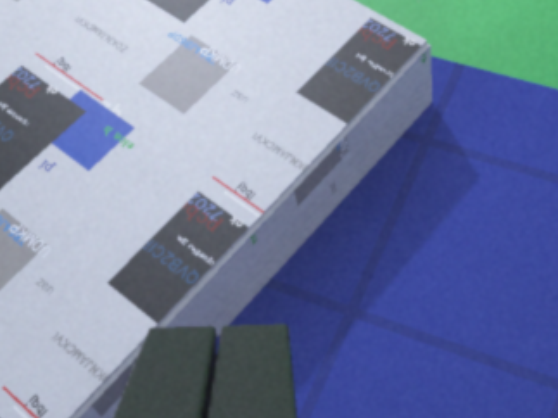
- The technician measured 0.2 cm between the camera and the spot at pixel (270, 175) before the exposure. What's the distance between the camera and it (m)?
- 0.2 cm can't be right. It looks like about 0.199 meters.
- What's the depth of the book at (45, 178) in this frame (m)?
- 0.207 meters
